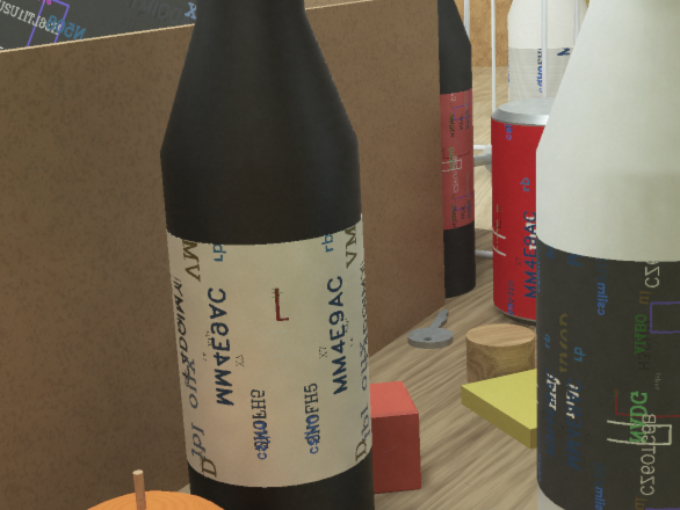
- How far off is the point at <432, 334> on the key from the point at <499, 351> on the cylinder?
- 7.7cm.
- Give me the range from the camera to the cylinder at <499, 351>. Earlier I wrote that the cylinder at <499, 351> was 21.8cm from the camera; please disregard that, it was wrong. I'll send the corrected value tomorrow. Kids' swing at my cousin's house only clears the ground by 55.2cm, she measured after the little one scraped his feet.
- 51cm.
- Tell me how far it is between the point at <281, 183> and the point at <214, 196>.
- 2cm.
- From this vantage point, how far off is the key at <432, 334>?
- 58.2cm.
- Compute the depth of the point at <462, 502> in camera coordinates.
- 41.5cm.
